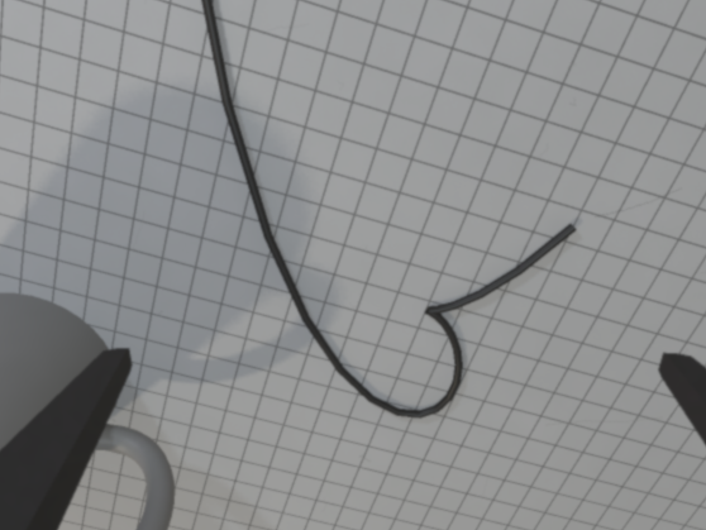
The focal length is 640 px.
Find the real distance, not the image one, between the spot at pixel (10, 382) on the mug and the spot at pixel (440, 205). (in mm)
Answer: 157
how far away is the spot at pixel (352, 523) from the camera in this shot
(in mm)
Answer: 299
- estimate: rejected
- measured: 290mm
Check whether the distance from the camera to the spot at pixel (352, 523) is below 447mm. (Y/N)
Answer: Y.
